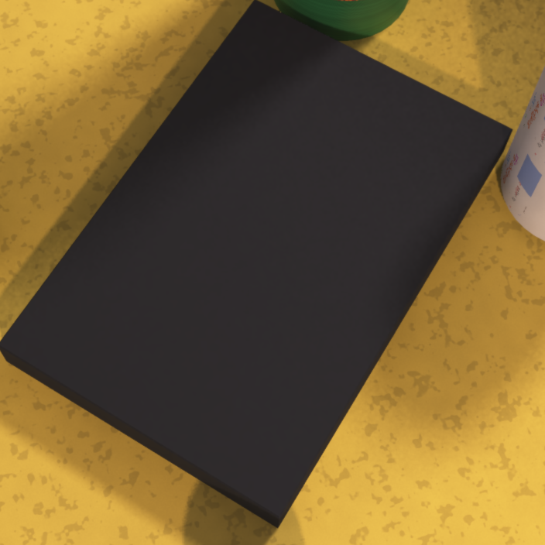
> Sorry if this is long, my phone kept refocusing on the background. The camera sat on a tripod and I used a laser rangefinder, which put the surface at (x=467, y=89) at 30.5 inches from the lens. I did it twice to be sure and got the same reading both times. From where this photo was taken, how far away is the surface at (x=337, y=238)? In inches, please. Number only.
27.3
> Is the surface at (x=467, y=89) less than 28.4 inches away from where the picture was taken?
No
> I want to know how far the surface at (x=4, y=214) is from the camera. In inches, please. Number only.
28.7
